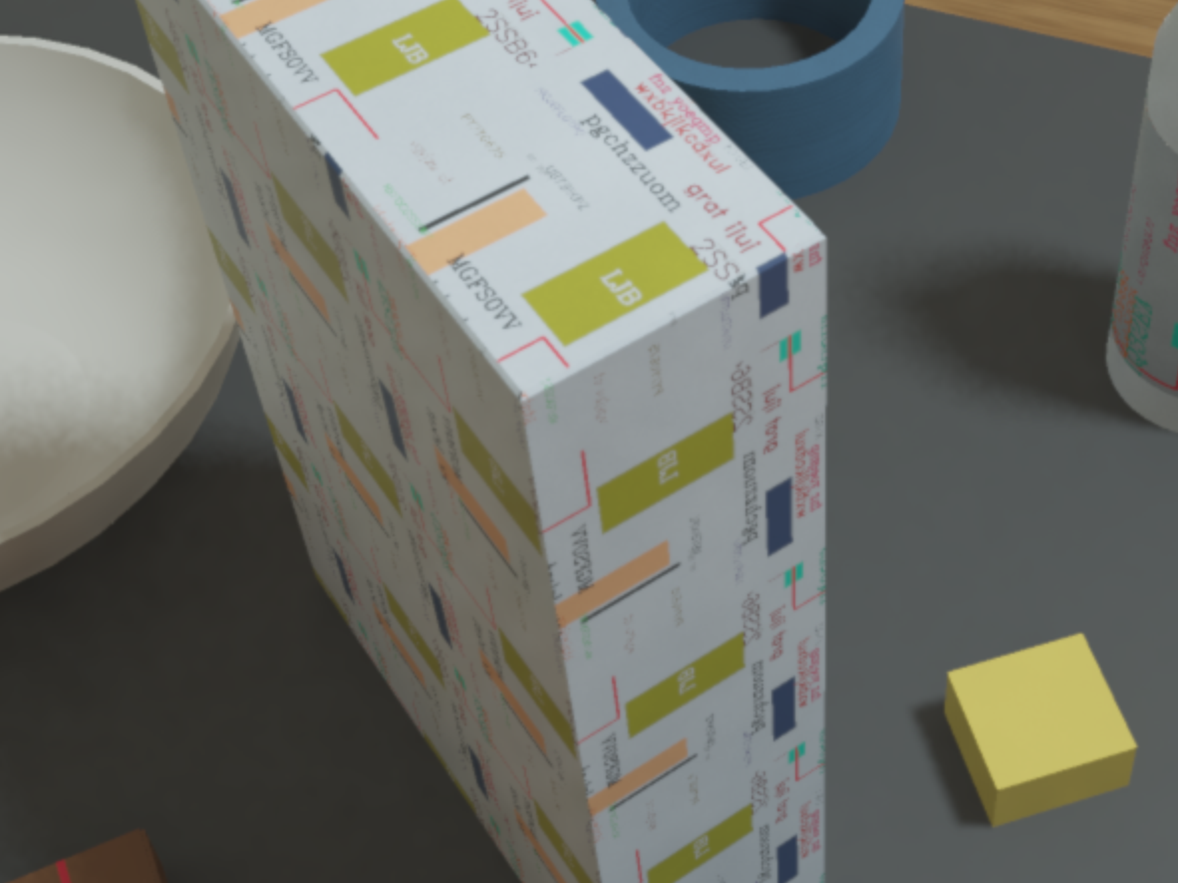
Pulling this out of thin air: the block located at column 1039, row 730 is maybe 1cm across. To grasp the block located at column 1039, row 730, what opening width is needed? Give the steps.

Depth ≈ 52.0 cm
Endpoints: (961, 752), (1115, 704)
Apparent size = sqrt((1115 - 961)^2 + (752 - 704)^2) = 161 px
Focal length ≈ 2140 px
Real size = depth * apparent size / focal length = 52.0 * 161 / 2140 = 3.9 cm
